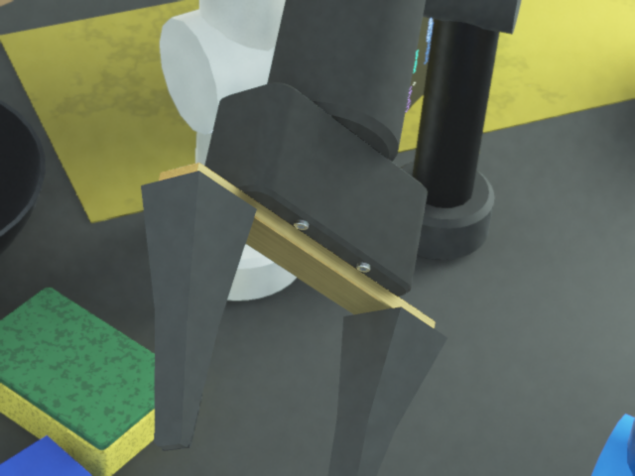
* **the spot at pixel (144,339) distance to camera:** 43.2 inches
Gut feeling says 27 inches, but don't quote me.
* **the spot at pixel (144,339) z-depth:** 43.2 inches
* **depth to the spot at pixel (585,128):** 50.3 inches
